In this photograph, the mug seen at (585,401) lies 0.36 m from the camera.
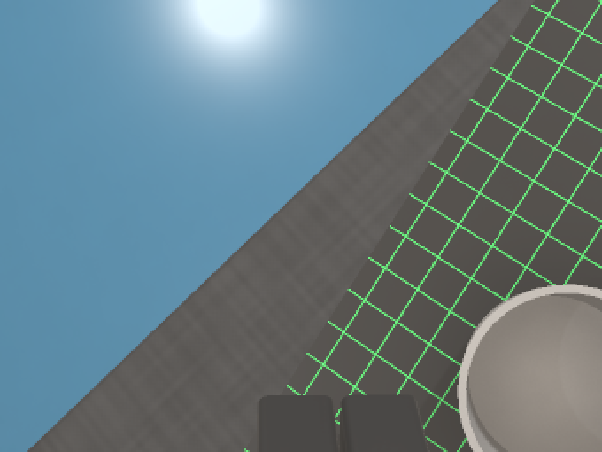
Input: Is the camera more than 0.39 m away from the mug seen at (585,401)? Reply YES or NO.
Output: NO
